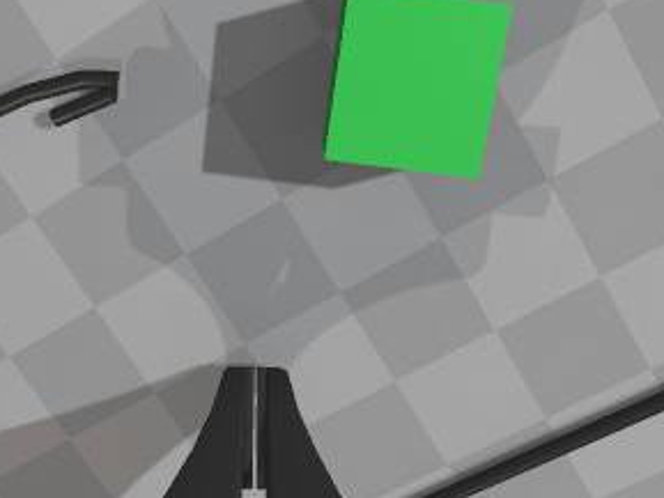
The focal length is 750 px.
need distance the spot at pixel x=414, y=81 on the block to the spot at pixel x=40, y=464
Going straight from the spot at pixel x=414, y=81 on the block to the spot at pixel x=40, y=464 covers 11.6 cm.

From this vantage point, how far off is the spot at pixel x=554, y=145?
Relative to the camera, the spot at pixel x=554, y=145 sits at a depth of 14.6 cm.

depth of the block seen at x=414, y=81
The distance from the camera to the block seen at x=414, y=81 is 12.3 cm.

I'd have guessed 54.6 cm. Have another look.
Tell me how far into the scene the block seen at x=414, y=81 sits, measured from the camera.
The depth of the block seen at x=414, y=81 is 12.3 cm.

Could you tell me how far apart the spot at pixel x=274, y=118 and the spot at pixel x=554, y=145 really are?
Straight-line distance, the spot at pixel x=274, y=118 to the spot at pixel x=554, y=145: 5.3 cm.

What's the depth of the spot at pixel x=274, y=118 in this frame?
The depth of the spot at pixel x=274, y=118 is 14.2 cm.

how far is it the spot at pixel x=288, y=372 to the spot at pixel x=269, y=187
Straight-line distance, the spot at pixel x=288, y=372 to the spot at pixel x=269, y=187: 4 cm.

